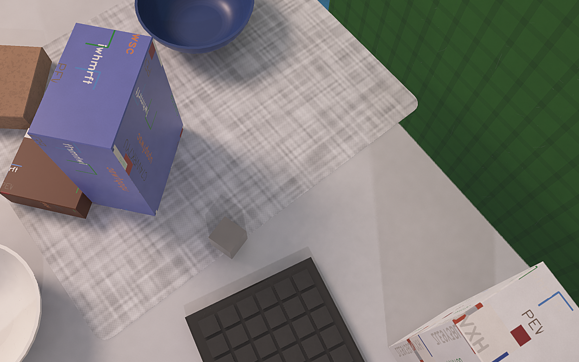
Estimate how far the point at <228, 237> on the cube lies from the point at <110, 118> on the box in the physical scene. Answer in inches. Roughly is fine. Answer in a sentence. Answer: The distance from the point at <110, 118> on the box to the point at <228, 237> on the cube is 6 in.
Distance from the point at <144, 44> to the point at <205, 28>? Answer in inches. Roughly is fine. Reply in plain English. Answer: Straight-line distance, the point at <205, 28> to the point at <144, 44>: 8 in.
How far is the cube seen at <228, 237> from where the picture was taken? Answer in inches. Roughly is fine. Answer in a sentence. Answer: The distance between the lens and the cube seen at <228, 237> is 20 in.
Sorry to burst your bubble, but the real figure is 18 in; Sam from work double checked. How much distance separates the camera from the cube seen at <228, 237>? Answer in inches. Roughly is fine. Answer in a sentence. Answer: The camera sees the cube seen at <228, 237> at a depth of 18 in.
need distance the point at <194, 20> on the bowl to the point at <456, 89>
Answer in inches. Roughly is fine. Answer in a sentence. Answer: Going straight from the point at <194, 20> on the bowl to the point at <456, 89> covers 20 in.
